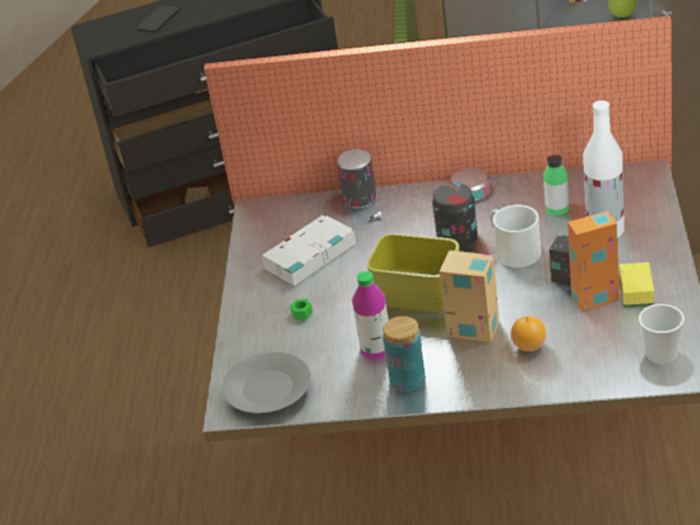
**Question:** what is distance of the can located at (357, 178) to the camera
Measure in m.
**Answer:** 3.24 m

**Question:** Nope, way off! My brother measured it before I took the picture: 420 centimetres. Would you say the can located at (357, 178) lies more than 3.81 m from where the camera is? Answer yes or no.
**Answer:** yes

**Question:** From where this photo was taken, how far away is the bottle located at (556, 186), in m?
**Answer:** 4.06 m

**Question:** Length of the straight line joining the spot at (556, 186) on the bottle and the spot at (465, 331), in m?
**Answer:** 0.56 m

